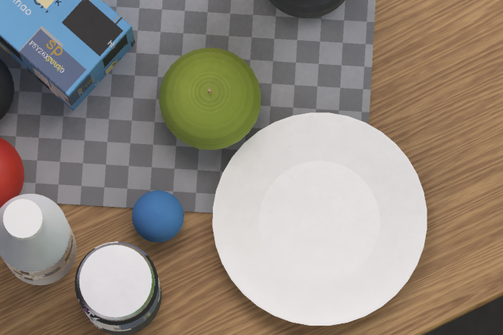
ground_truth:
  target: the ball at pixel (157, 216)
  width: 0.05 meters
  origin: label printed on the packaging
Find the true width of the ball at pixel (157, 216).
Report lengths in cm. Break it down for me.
Actual size ≈ 5.0 cm (from the question)
So the width is 5.0 cm.
